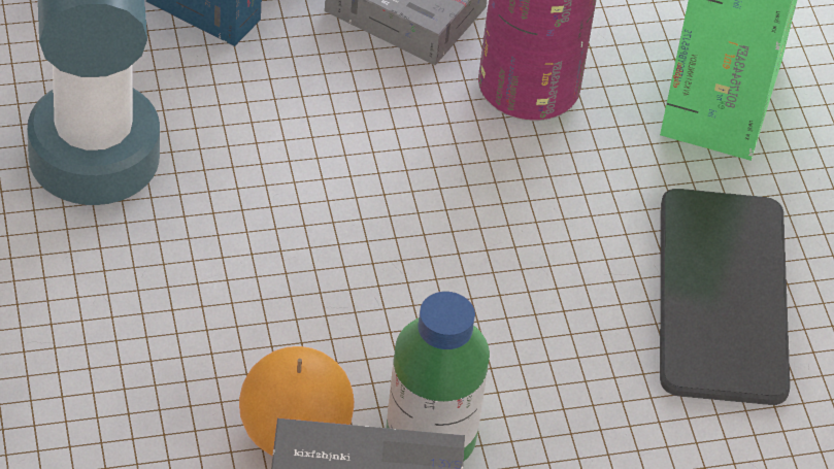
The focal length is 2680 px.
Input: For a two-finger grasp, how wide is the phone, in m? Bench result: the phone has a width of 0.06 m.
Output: 0.06 meters.
